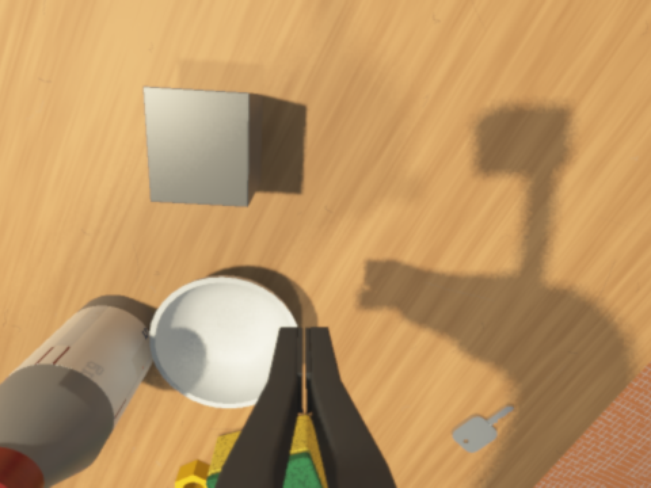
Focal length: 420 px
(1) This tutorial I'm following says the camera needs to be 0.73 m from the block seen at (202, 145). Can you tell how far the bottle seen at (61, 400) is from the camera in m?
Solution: Approx. 0.172 m.
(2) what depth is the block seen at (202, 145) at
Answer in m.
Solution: Approx. 0.17 m.
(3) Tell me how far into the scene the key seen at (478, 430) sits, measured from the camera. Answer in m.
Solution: Approx. 0.294 m.
